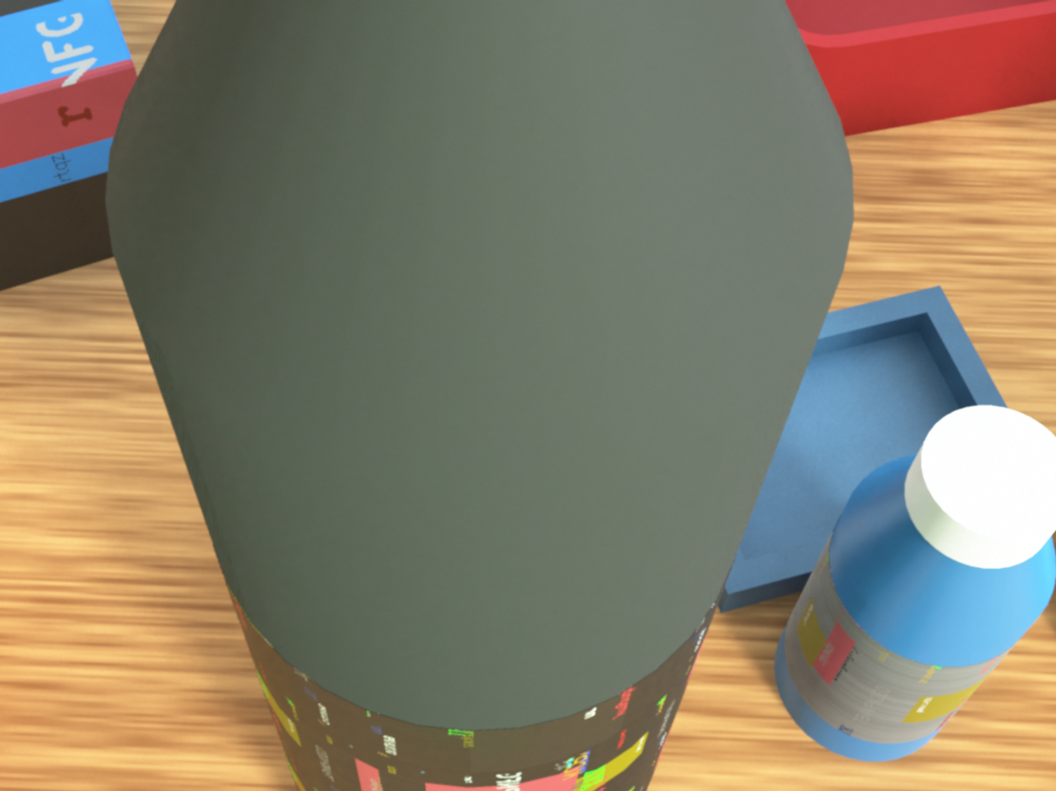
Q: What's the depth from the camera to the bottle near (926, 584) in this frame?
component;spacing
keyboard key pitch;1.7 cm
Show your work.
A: True size ≈ 4.5 cm
Edges: (843, 512), (1008, 651)
Size in pixels = sqrt((1008 - 843)^2 + (651 - 512)^2) = 216 px
Focal length ≈ 1450 px
Distance from the camera = focal length * true size / size in pixels = 1450 * 4.5 / 216 = 30.2 cm
